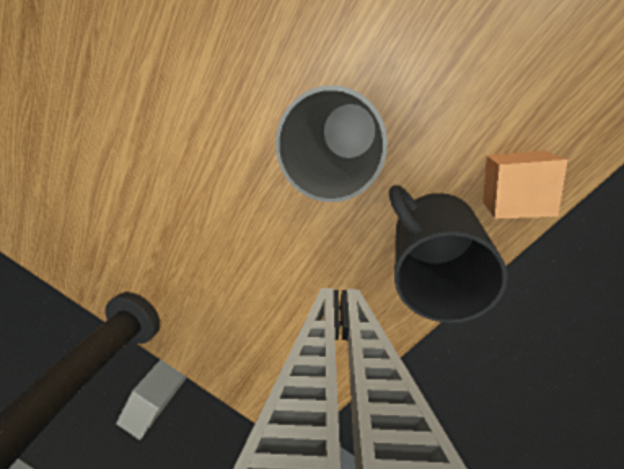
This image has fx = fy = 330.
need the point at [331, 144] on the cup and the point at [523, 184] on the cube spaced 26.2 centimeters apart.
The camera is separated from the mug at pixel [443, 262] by 37.3 centimeters.
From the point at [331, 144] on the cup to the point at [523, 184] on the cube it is 17.9 centimeters.
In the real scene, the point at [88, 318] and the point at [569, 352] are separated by 256.5 centimeters, point to point.
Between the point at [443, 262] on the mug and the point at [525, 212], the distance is 10.1 centimeters.
